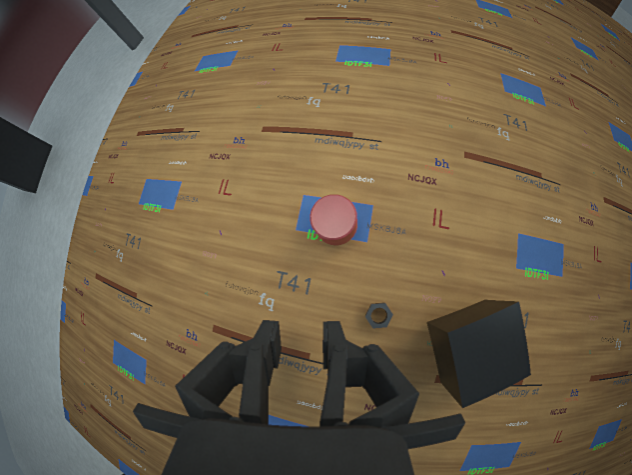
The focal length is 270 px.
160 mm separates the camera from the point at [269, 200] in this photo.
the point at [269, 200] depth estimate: 160 mm
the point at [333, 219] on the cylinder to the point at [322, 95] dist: 98 mm
